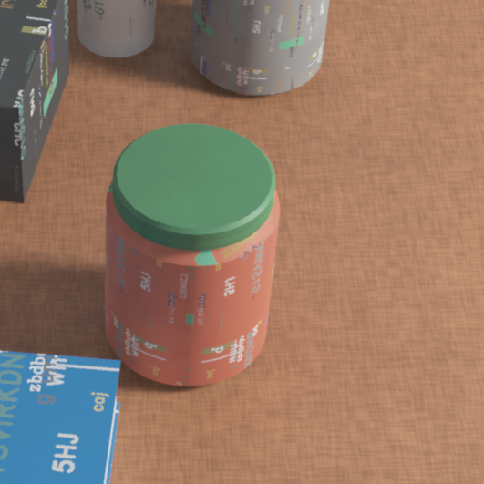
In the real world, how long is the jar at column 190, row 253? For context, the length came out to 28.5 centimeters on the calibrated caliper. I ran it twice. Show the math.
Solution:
Actual size ~ 28.5 cm (as stated)
So the length is 28.5 cm.
